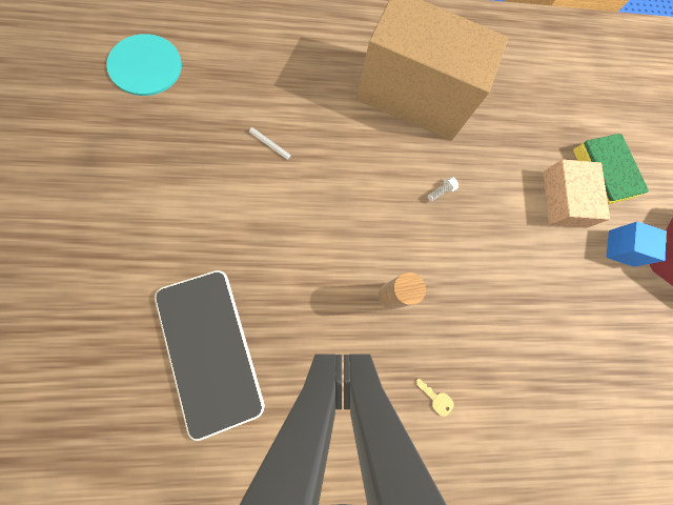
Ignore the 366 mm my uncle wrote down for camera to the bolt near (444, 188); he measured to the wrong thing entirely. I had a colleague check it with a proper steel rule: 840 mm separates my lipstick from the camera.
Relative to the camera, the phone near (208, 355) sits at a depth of 355 mm.
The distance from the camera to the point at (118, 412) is 342 mm.
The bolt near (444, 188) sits 421 mm from the camera.
